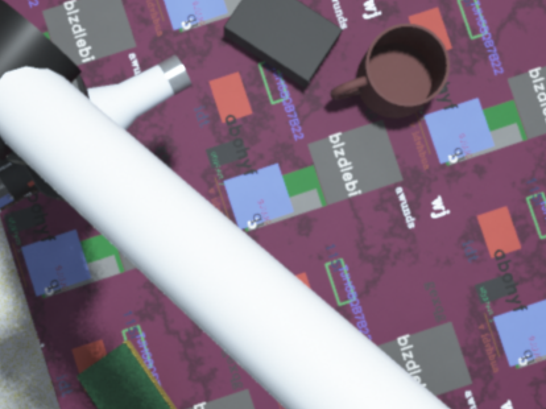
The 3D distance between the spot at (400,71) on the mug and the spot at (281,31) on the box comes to 5.5 inches.
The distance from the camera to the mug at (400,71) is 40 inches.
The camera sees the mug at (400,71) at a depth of 40 inches.
